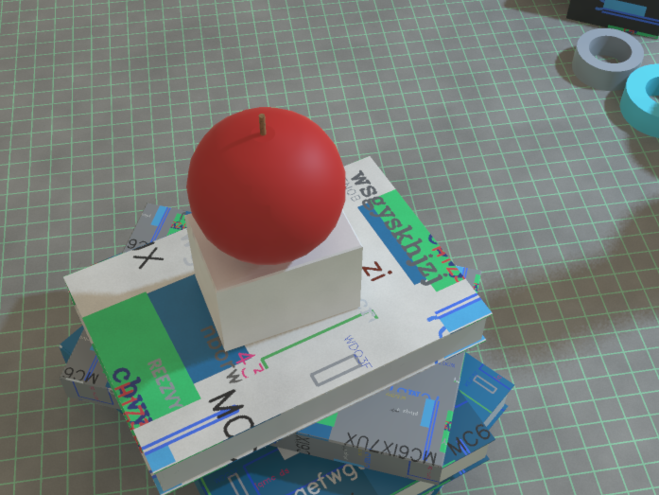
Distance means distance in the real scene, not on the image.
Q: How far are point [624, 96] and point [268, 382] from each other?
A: 38.7 centimetres
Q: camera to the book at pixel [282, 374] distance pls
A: 45.5 centimetres
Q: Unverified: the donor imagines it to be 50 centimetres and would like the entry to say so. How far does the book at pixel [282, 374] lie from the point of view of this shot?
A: 45.5 centimetres
